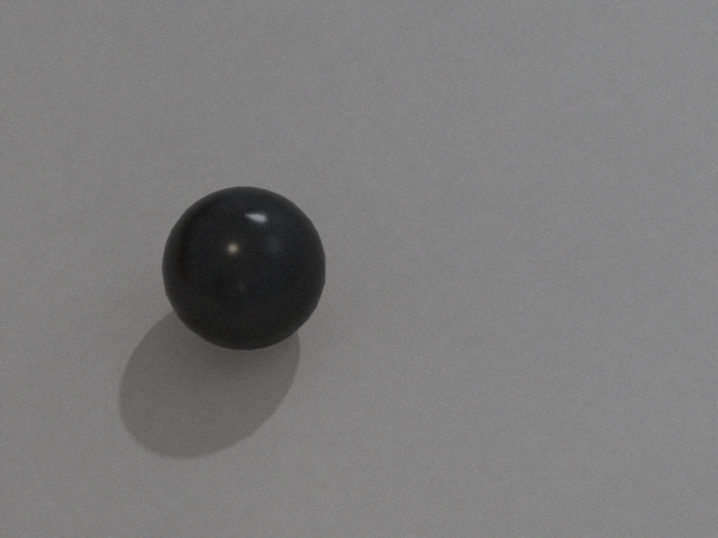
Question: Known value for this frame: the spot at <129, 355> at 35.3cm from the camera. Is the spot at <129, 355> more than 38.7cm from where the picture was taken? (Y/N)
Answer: N.

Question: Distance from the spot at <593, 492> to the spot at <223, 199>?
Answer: About 9.2cm.

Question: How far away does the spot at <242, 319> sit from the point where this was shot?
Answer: About 33.3cm.

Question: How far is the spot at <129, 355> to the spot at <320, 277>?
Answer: About 4.4cm.

